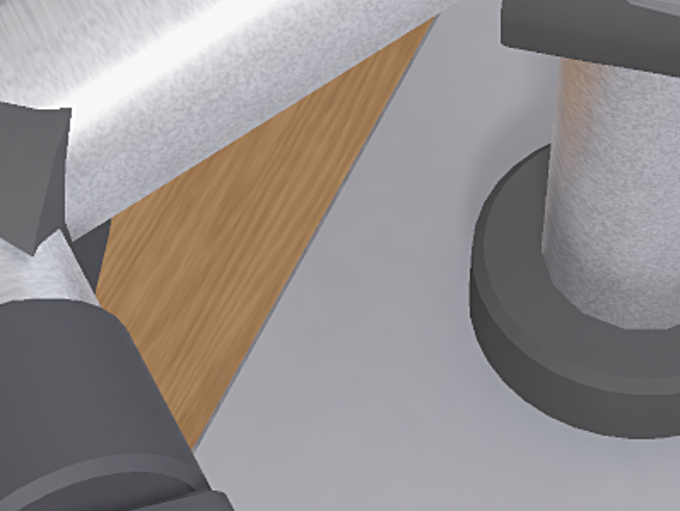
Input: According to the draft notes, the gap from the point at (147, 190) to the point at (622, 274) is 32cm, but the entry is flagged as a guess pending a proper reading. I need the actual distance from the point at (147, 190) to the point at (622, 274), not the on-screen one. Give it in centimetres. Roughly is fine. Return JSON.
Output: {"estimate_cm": 31}
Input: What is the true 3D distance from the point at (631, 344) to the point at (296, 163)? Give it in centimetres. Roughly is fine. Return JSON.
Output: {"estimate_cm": 116}
